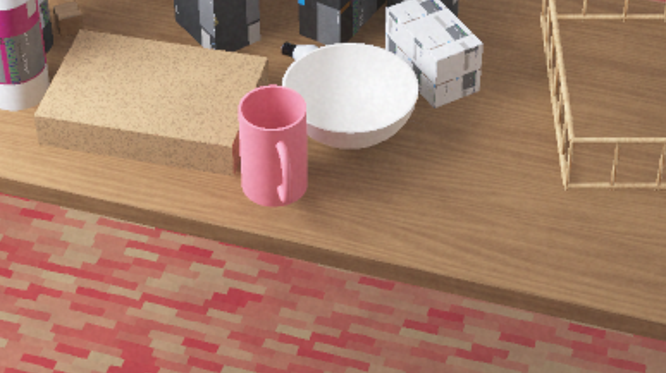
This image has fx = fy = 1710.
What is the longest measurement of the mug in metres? Approx. 0.13 m.
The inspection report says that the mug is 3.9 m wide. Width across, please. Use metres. 3.9 m can't be right. It looks like about 0.07 m.
